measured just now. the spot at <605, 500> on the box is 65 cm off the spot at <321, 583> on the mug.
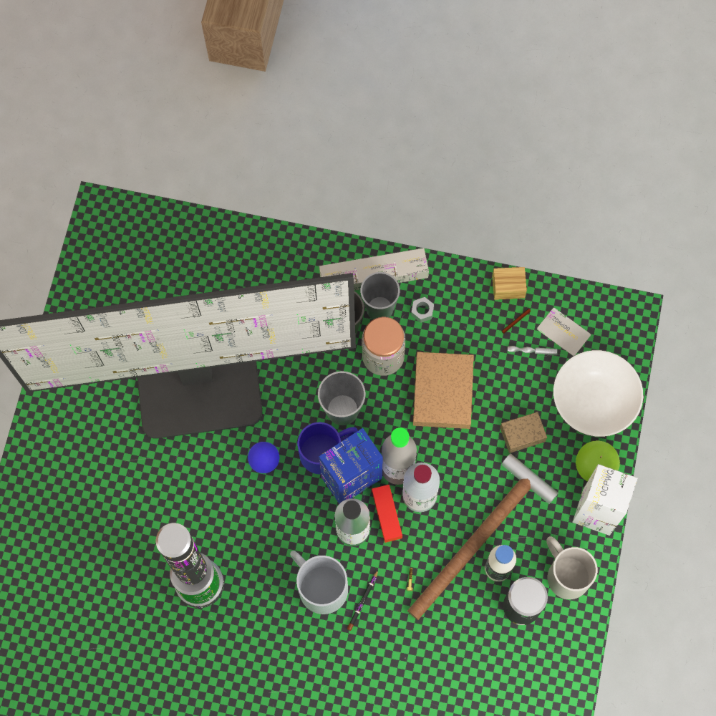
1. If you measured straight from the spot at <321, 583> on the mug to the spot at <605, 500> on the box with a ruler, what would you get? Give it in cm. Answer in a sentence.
In the real scene, the spot at <321, 583> on the mug and the spot at <605, 500> on the box are separated by 65 cm, point to point.
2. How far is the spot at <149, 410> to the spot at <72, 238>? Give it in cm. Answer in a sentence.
Measured in 3D, the distance from the spot at <149, 410> to the spot at <72, 238> is 47 cm.
